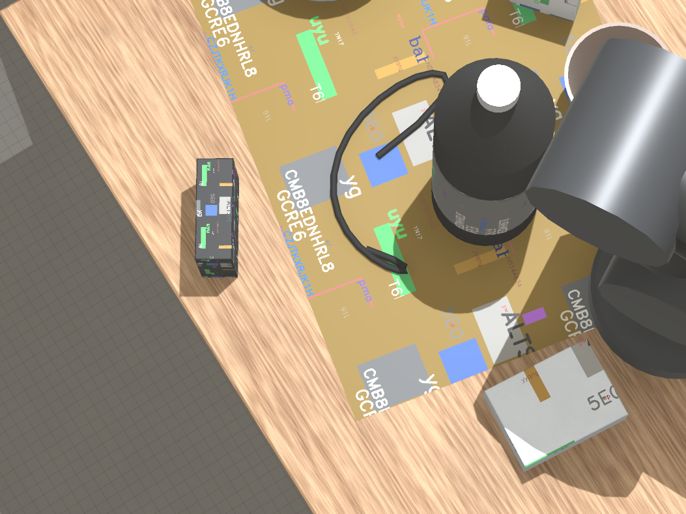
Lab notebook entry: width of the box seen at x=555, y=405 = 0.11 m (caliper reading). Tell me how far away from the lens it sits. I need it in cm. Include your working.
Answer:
Physical size = 11.0 cm (from the question)
Endpoints: (502, 432), (608, 377)
Apparent size = √((608 - 502)² + (432 - 377)²) = 119 px
Focal length ≈ 2460 px
Distance from the camera = focal length · physical size / apparent size = 2460 · 11.0 / 119 = 227.4 cm
